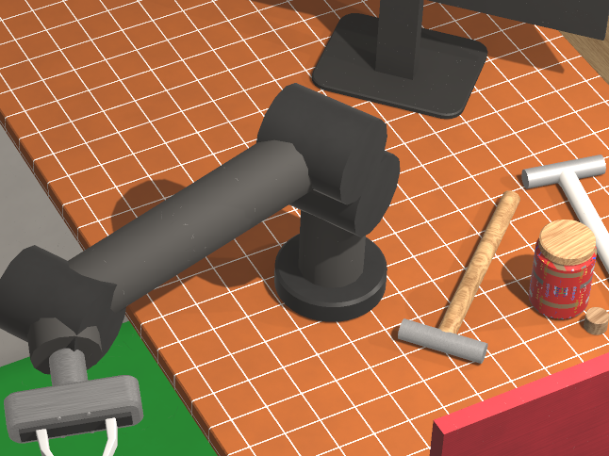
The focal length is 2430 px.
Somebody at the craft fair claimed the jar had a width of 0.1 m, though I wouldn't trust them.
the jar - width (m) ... 0.07
